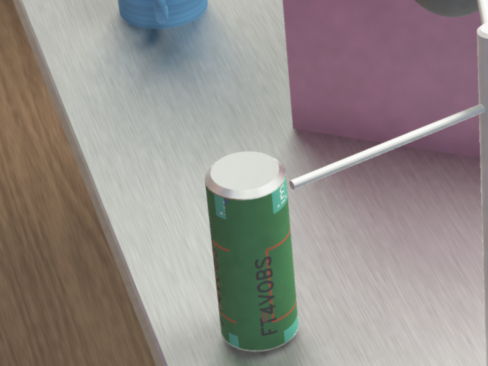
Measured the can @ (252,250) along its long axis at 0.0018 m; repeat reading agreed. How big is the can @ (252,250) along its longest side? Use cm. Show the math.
0.0018 m can't be right, so I'll go by the picture.
Distance from the camera ≈ 151.7 cm
Opposite edges: (243, 151), (260, 351)
Size in pixels = sqrt((260 - 243)^2 + (351 - 151)^2) = 201 px
Focal length ≈ 2270 px
Actual size = distance from the camera * size in pixels / focal length = 151.7 * 201 / 2270 = 13.4 cm
